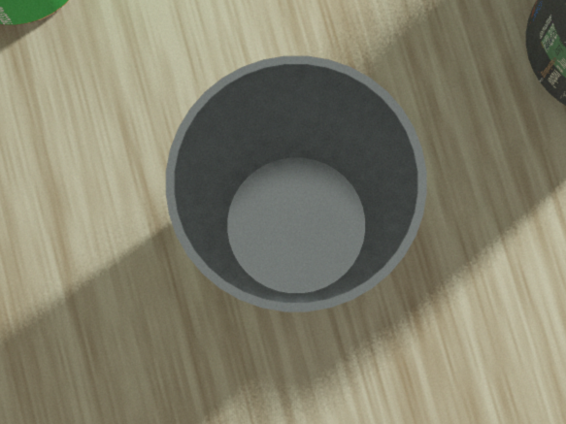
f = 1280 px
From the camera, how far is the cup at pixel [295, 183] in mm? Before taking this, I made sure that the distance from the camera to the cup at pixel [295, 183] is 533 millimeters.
533

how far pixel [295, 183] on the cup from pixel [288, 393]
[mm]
86

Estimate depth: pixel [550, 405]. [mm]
520

